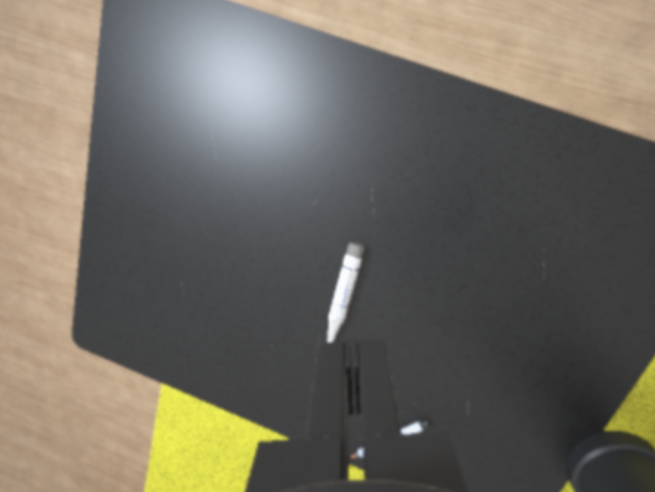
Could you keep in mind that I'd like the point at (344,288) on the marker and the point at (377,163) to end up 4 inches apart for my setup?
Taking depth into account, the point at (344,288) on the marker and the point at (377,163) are 4.8 inches apart.
